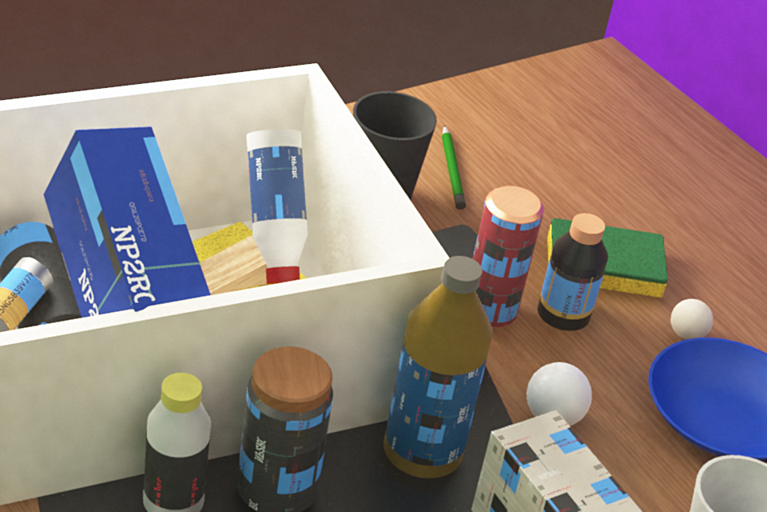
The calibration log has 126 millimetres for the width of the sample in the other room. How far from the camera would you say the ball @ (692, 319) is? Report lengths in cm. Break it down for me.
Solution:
Physical size ~ 3.9 cm
Edge pixels: (671, 321), (712, 316)
Size in the image = sqrt((712 - 671)**2 + (321 - 316)**2) = 41 px
Focal length ~ 1540 px
Distance from the camera = focal length * physical size / size in the image = 1540 * 3.9 / 41 = 146.5 cm
